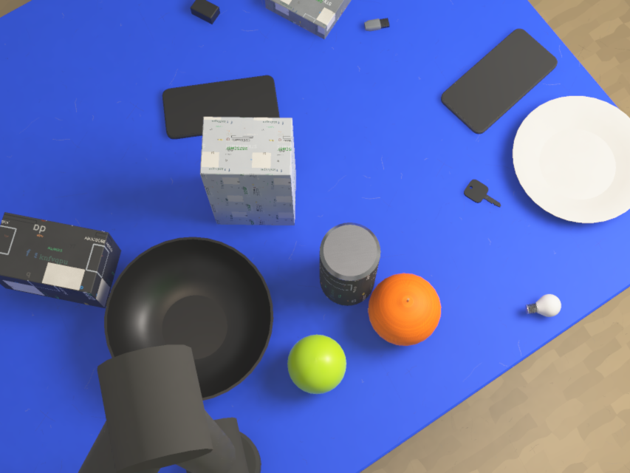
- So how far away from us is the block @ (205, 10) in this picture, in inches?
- roughly 47.2 inches
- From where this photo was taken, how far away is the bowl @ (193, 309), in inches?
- roughly 42.9 inches
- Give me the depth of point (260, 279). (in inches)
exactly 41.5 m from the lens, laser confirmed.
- It looks closer to 41.5 inches, so I'd double-check that 41.5 m.
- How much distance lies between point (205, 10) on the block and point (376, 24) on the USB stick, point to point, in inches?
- roughly 8.8 inches
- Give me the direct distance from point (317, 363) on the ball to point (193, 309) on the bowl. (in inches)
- roughly 7 inches
